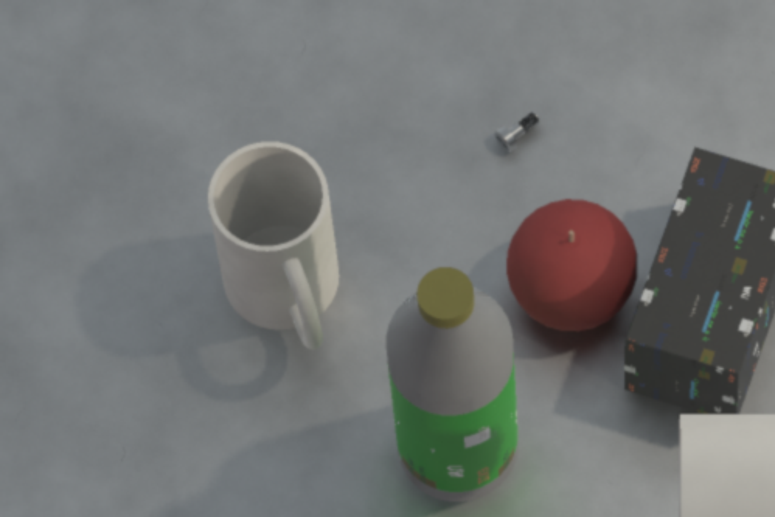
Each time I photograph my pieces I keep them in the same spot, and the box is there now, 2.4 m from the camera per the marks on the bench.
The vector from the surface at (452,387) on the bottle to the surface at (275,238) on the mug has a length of 0.22 m.
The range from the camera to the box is 2.4 m.
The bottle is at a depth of 2.3 m.
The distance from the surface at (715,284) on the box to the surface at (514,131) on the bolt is 0.16 m.
